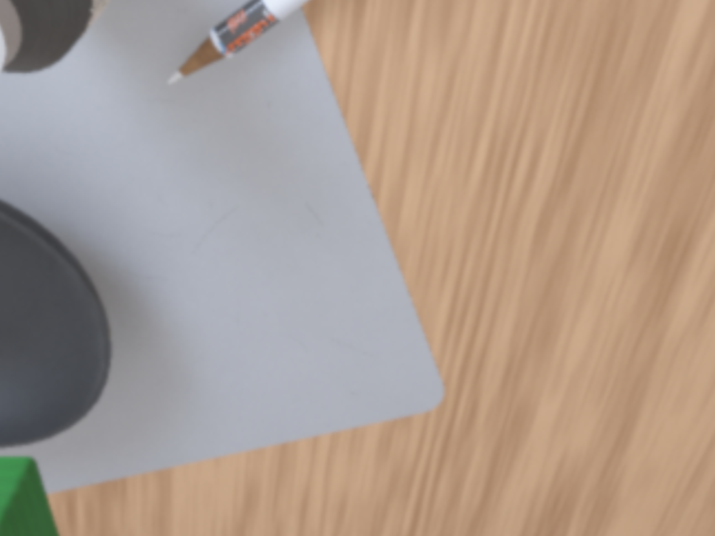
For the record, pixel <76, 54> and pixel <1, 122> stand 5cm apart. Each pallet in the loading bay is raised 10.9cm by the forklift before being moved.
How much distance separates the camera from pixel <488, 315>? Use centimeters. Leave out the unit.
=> 47.7
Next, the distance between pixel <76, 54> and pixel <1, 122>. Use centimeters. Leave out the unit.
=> 5
